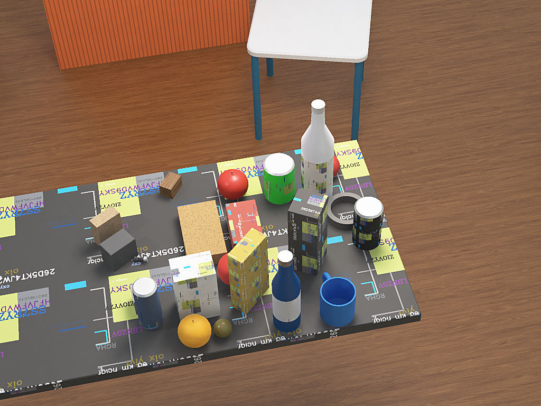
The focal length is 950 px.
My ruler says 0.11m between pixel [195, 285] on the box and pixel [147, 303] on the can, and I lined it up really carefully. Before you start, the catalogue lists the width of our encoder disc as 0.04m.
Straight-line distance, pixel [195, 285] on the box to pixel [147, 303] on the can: 0.11m.
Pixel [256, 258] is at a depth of 2.04m.
